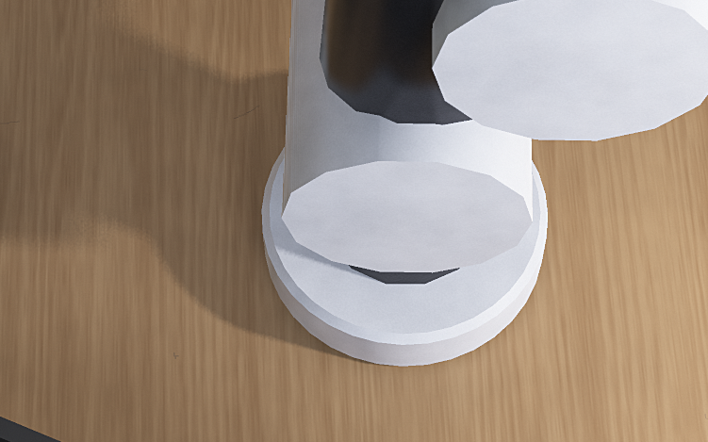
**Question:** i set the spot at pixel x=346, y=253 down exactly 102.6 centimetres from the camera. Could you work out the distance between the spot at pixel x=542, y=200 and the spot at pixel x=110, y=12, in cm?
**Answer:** Roughly 31.1 cm

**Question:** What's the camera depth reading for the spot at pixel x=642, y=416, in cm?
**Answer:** Roughly 111.6 cm

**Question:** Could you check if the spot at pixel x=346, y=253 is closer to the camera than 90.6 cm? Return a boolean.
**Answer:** False

